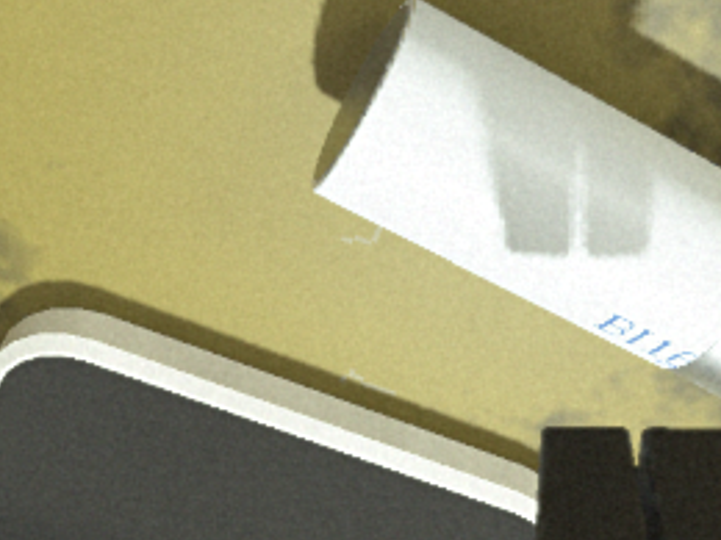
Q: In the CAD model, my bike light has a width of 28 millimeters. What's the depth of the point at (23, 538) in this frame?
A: About 160 millimeters
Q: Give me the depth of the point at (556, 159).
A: About 109 millimeters
